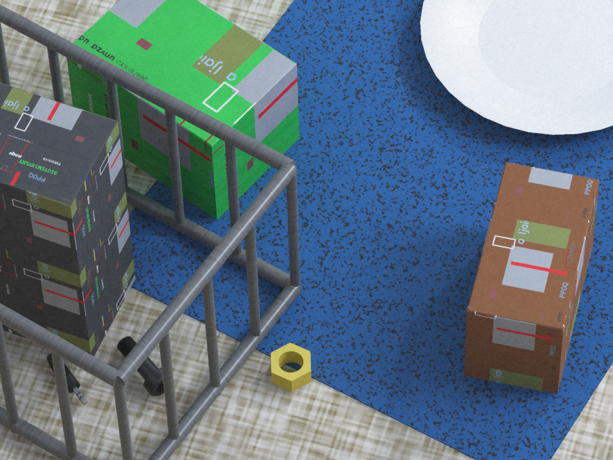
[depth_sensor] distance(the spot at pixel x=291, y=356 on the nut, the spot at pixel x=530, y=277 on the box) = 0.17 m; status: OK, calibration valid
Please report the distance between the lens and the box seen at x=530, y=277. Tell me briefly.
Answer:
Depth: 2.02 m.
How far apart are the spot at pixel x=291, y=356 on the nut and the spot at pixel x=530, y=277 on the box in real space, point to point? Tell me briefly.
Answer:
Straight line: 0.17 m.
